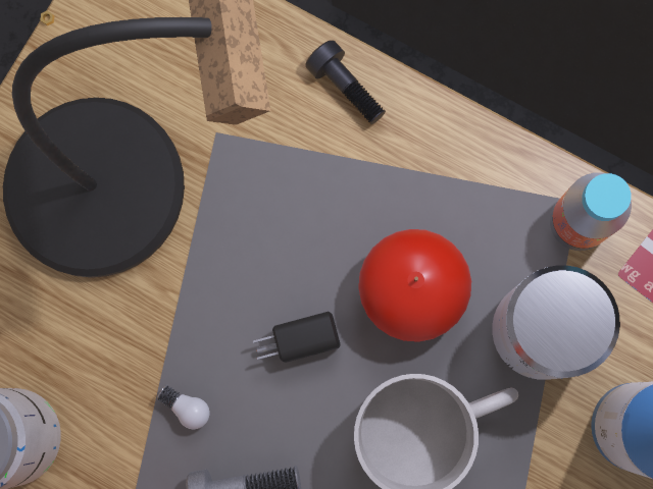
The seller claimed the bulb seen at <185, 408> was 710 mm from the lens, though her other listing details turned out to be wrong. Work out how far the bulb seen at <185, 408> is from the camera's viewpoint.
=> 808 mm
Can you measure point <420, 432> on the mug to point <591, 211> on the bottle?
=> 213 mm
